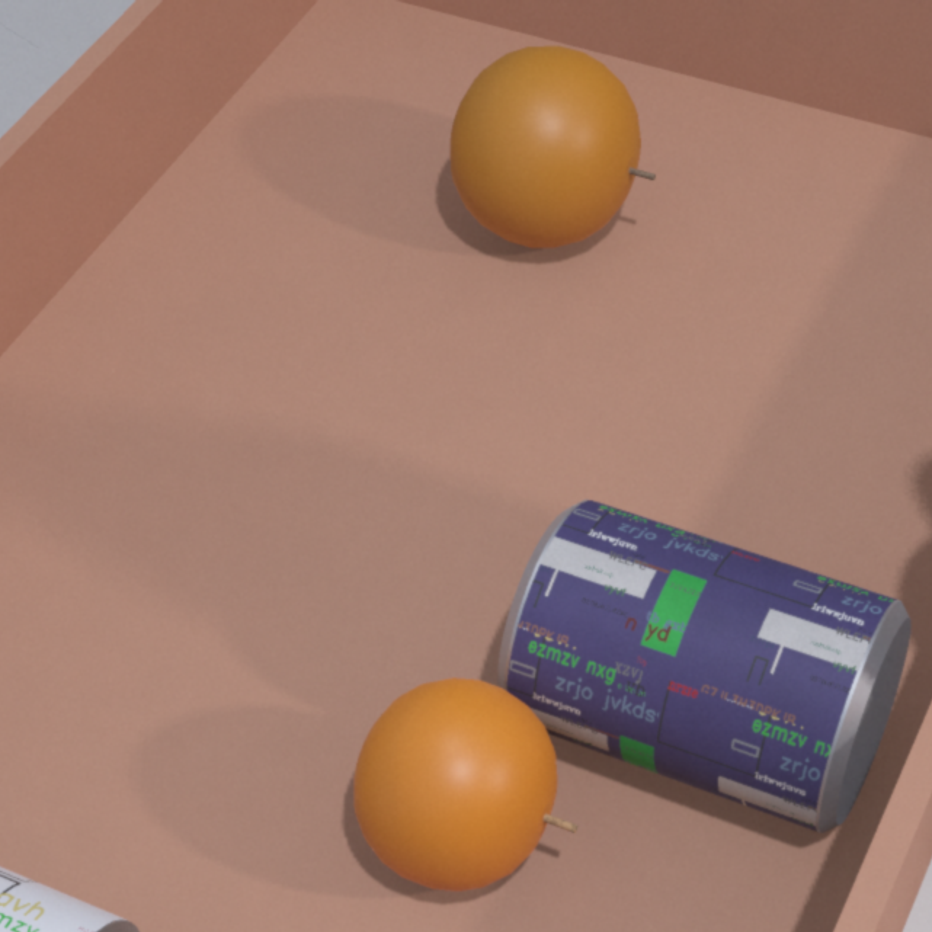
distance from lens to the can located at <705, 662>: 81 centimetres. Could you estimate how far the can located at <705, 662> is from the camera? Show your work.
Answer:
Distance from the camera = 81.0 cm (as stated)
Answer: 81.0 cm
